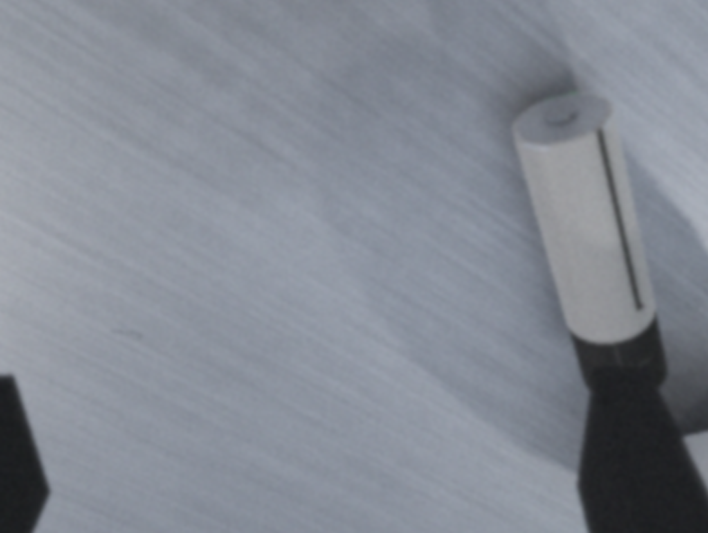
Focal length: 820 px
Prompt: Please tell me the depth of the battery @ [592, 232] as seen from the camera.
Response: It's roughly 149 mm from the lens.

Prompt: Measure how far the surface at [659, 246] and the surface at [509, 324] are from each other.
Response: It's about 37 mm.

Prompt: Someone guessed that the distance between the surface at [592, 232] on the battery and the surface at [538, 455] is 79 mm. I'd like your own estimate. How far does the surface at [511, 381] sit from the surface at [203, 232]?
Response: About 79 mm.

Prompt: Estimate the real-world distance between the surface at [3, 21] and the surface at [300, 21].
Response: About 52 mm.

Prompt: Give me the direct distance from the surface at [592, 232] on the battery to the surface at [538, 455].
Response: Approximately 80 mm.

